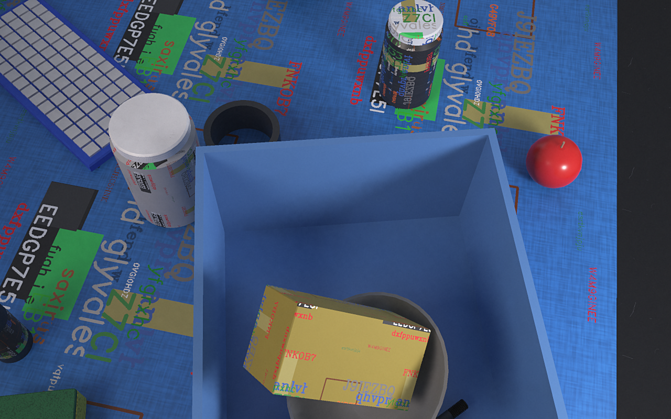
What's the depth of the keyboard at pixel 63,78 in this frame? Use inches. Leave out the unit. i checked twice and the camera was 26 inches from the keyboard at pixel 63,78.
26

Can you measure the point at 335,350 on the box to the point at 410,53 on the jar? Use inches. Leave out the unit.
11.9

